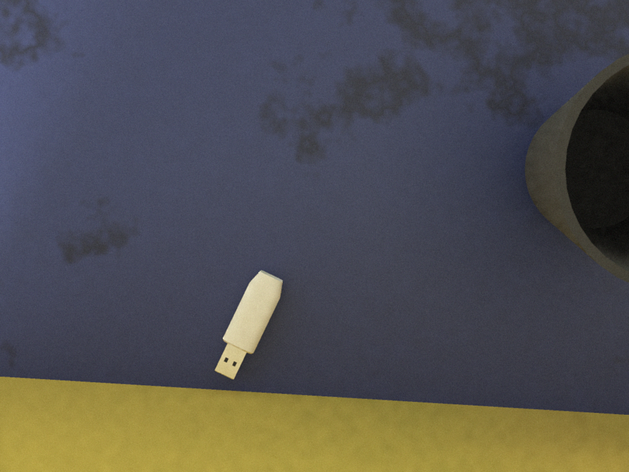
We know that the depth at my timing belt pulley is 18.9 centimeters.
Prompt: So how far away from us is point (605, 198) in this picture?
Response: about 45.6 centimeters

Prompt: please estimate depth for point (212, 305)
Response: about 46.3 centimeters

